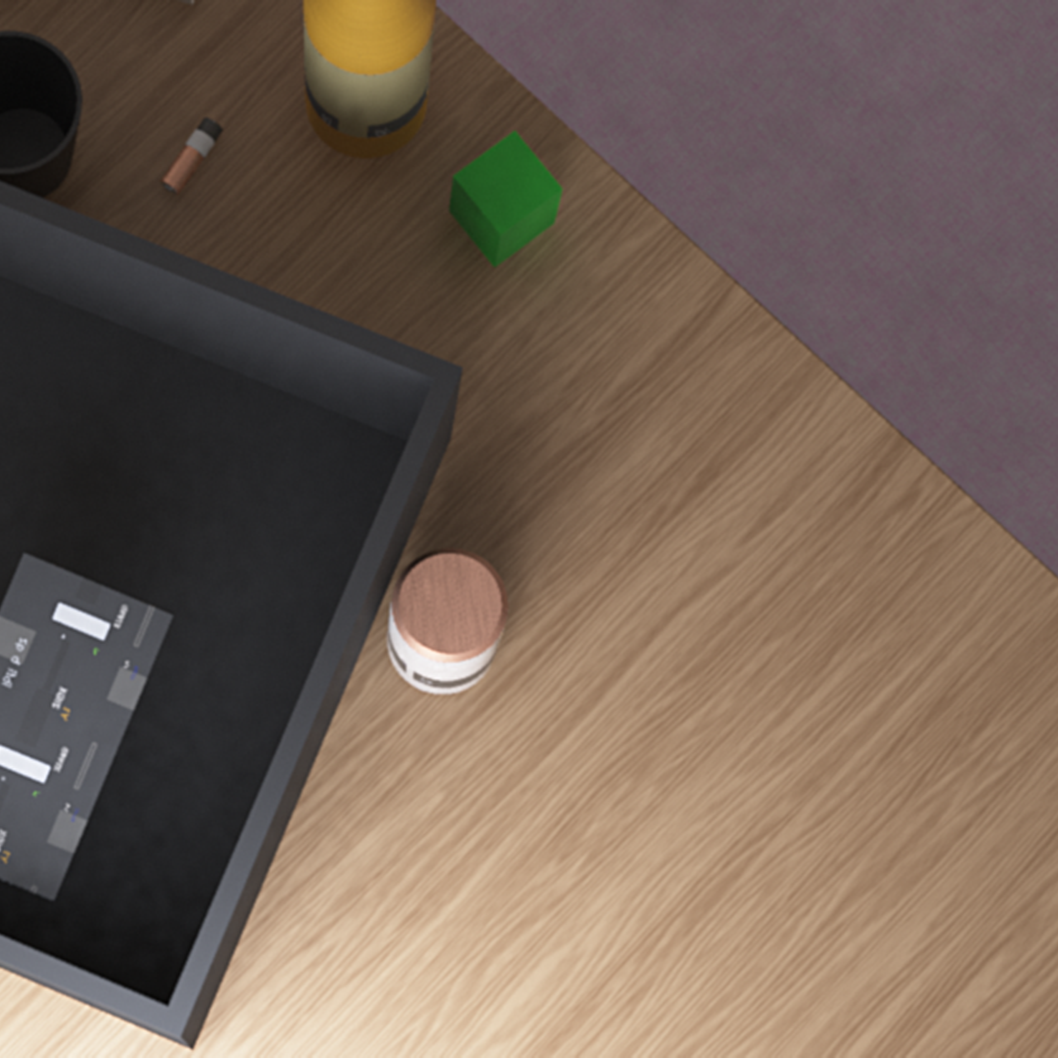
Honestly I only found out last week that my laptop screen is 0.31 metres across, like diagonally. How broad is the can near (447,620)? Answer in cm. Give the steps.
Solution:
Depth: about 176.8 cm
Edges: (392, 604), (500, 638)
Apparent size = sqrt((500 - 392)^2 + (638 - 604)^2) = 113 px
Focal length: about 3140 px
Physical size = depth * apparent size / focal length = 176.8 * 113 / 3140 = 6.4 cm
